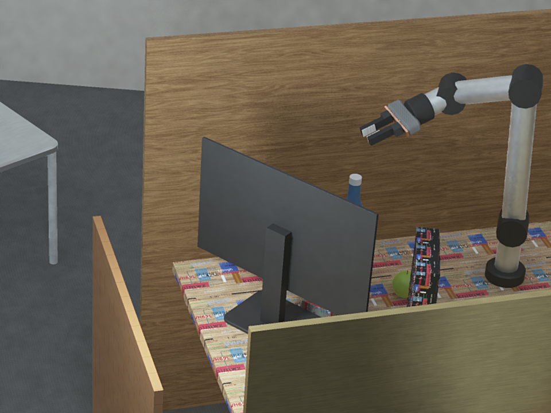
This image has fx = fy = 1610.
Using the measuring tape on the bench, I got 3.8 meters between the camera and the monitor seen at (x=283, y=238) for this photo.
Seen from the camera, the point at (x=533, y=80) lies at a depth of 3.87 meters.
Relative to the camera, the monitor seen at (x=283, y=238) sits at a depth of 3.8 meters.
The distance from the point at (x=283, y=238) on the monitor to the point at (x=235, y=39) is 0.69 meters.
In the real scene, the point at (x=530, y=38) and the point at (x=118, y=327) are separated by 1.48 meters, point to point.
